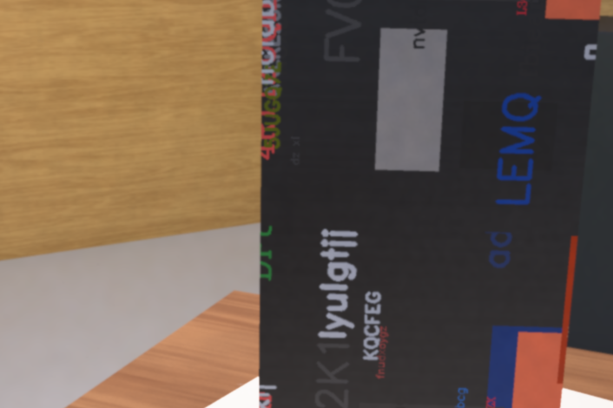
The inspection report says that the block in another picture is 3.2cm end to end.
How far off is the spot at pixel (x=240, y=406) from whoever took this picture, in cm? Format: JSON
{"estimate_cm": 37.7}
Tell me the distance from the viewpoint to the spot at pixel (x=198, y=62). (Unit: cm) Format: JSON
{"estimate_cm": 298.3}
